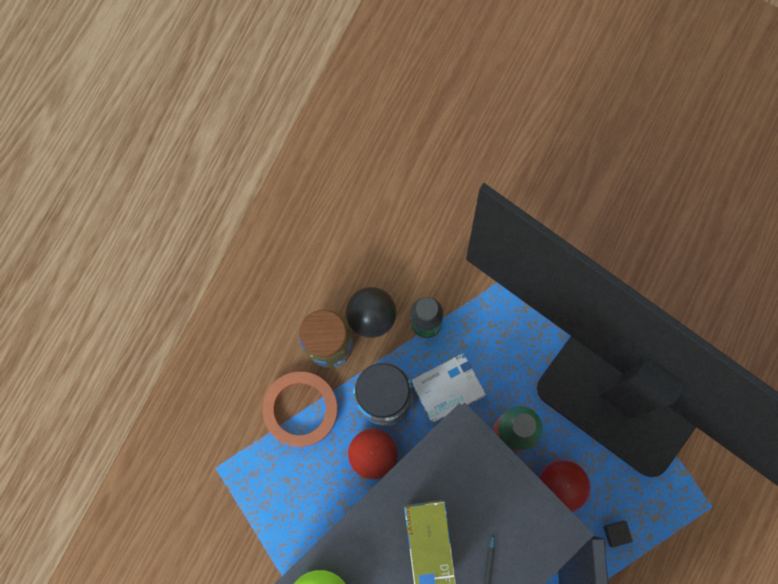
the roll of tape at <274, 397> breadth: 109 mm
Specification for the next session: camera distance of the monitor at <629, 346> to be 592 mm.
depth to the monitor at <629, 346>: 1307 mm
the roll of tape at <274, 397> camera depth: 1555 mm
